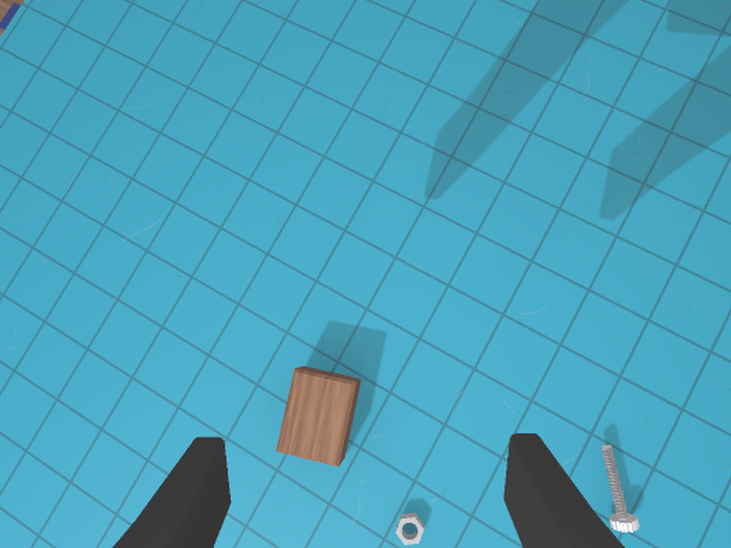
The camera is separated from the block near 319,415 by 17 cm.
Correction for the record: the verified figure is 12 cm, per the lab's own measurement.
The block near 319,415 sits 12 cm from the camera.
